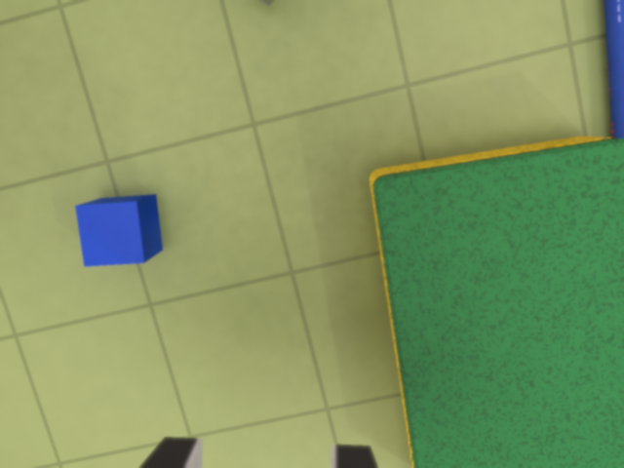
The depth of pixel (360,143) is 6.7 inches.
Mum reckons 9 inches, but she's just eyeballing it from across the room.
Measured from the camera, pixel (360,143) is 6.7 inches away.
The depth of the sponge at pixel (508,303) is 5.8 inches.
